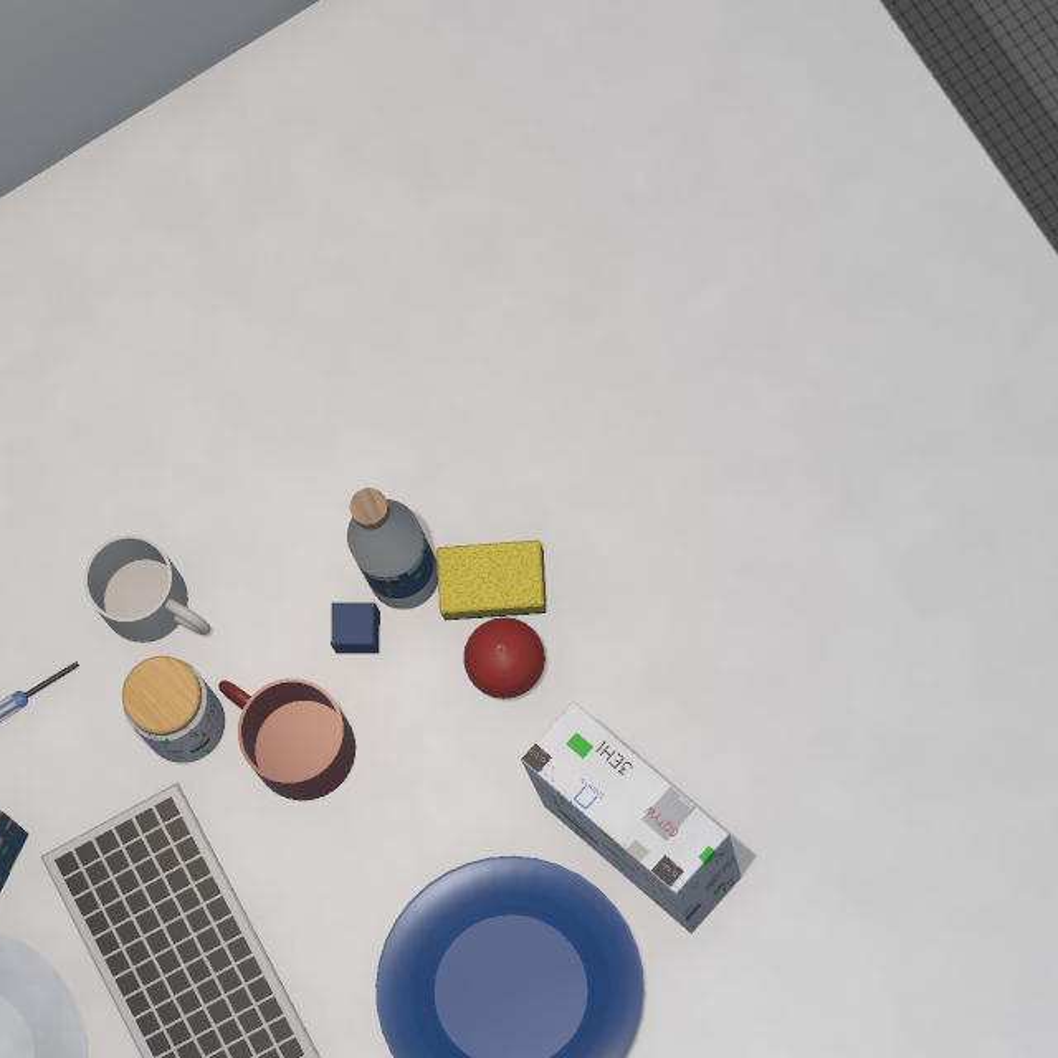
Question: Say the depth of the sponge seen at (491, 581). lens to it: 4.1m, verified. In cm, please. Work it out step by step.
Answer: Depth = 410.0 cm (your figure)
There's nothing to calculate: the depth is 410.0 cm.
